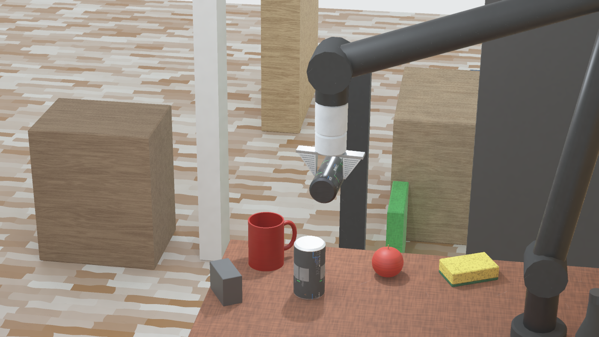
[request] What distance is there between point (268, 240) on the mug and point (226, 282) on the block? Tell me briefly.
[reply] Estimated: 0.6 feet.
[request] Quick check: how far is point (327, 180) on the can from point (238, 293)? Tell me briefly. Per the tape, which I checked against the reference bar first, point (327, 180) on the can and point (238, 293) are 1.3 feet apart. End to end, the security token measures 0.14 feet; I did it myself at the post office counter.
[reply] It comes to 1.3 feet.
